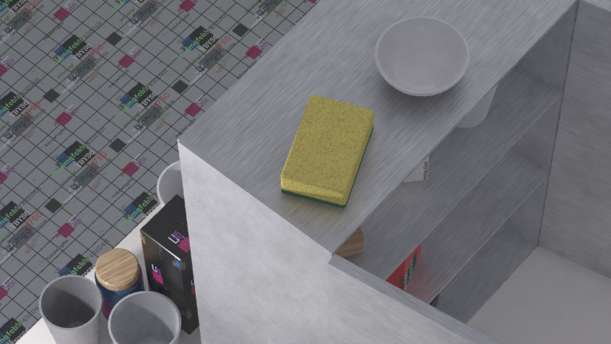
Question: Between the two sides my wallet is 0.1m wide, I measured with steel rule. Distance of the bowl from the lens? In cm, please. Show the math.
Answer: True size ≈ 10.0 cm
Opposite edges: (375, 56), (469, 56)
Size in pixels = 469 - 375 = 94 px
Focal length ≈ 2110 px
Depth = focal length × true size / size in pixels = 2110 × 10.0 / 94 = 224.5 cm
